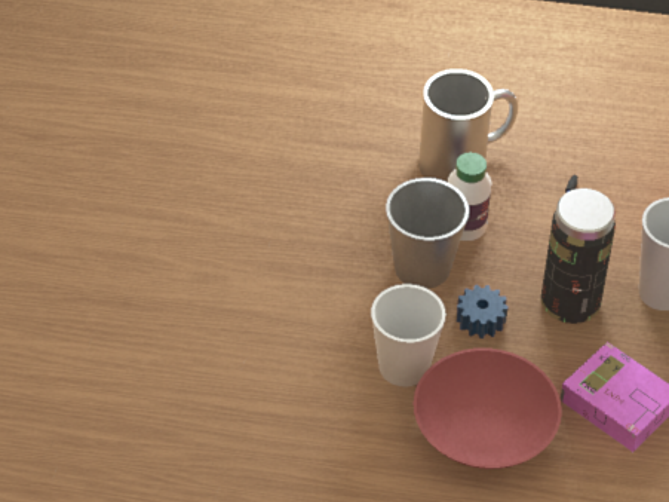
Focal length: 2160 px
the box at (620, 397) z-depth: 205 centimetres
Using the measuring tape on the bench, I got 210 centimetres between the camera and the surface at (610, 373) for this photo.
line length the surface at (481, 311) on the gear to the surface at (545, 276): 7 centimetres
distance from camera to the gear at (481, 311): 215 centimetres
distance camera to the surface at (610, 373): 210 centimetres
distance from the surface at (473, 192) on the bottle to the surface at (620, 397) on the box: 27 centimetres
